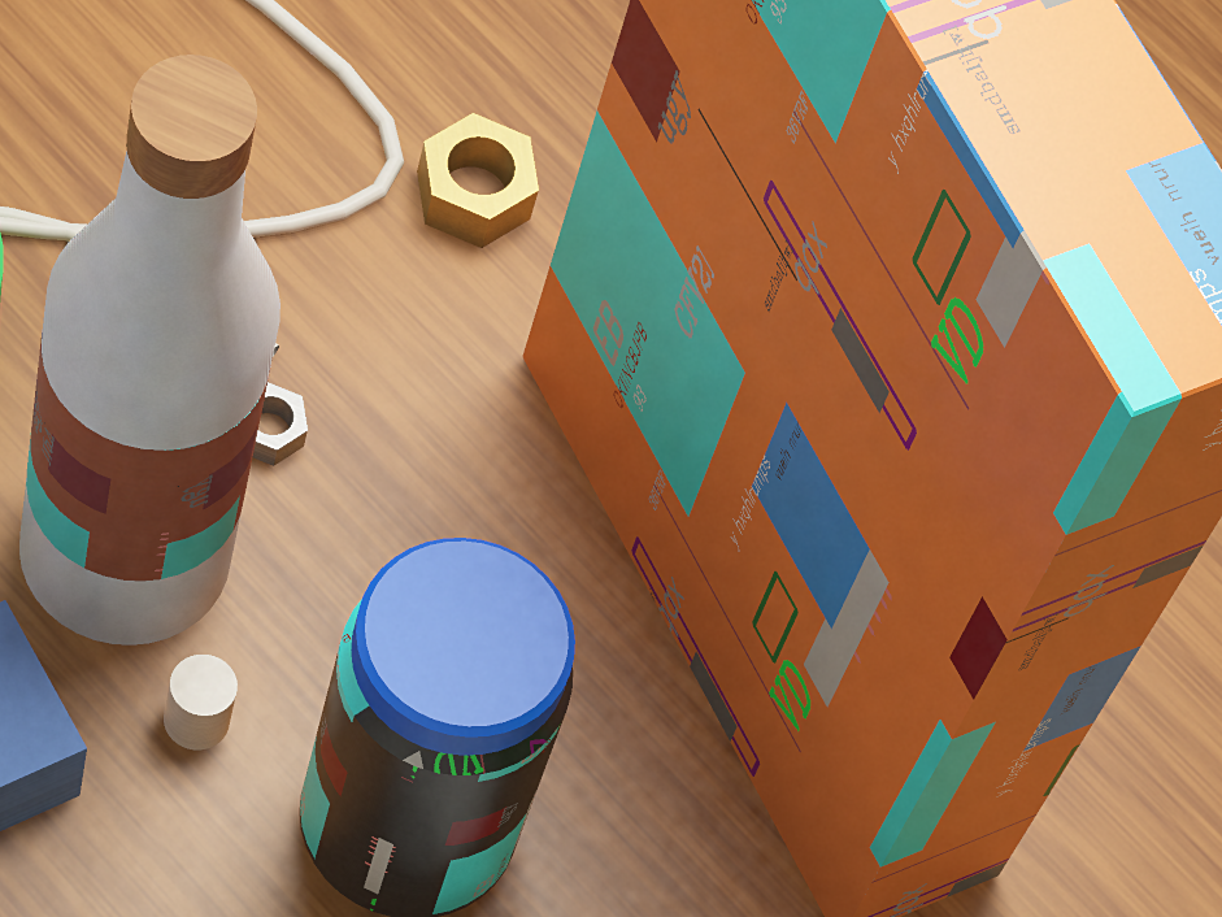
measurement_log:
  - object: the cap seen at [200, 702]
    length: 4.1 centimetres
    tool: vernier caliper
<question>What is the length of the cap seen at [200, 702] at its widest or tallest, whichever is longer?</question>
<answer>The longest visible dimension of the cap seen at [200, 702] is 4.1 centimetres.</answer>
